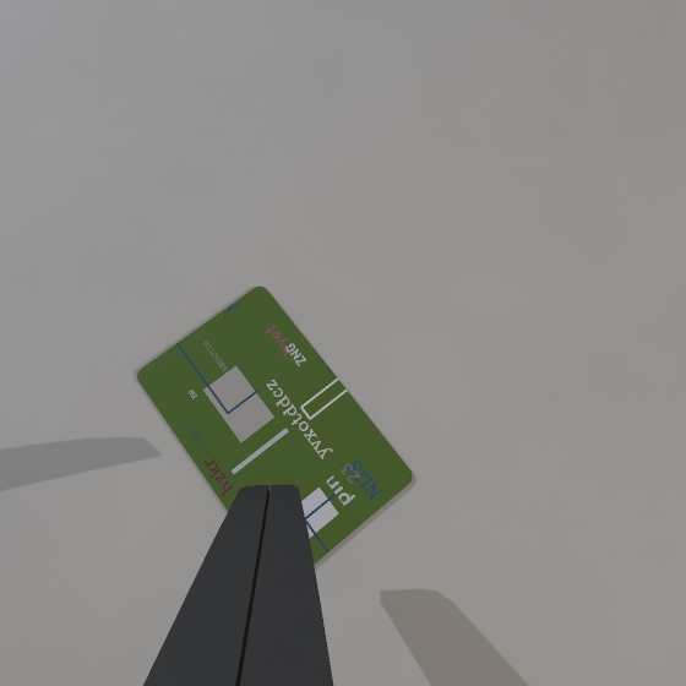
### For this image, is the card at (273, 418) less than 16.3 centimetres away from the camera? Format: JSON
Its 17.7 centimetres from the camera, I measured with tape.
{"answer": false}

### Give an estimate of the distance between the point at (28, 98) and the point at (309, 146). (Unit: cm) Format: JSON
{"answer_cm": 13.2}

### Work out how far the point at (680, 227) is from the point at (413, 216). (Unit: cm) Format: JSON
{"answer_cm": 11.4}

